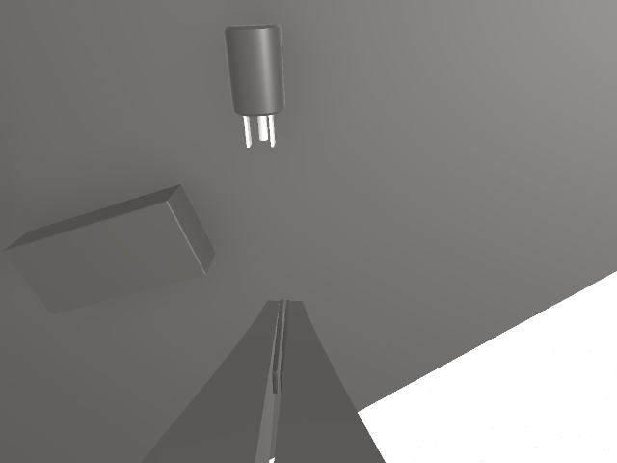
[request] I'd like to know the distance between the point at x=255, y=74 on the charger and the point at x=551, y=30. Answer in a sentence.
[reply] The distance from the point at x=255, y=74 on the charger to the point at x=551, y=30 is 148 mm.
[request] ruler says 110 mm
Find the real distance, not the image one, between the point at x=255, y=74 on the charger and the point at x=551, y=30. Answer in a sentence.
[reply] In the real scene, the point at x=255, y=74 on the charger and the point at x=551, y=30 are separated by 110 mm, point to point.
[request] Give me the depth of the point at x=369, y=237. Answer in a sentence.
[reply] The camera sees the point at x=369, y=237 at a depth of 196 mm.
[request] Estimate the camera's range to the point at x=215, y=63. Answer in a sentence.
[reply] Seen from the camera, the point at x=215, y=63 lies at a depth of 162 mm.
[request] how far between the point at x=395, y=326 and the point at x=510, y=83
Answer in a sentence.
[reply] A straight line from the point at x=395, y=326 to the point at x=510, y=83 would be 128 mm long.
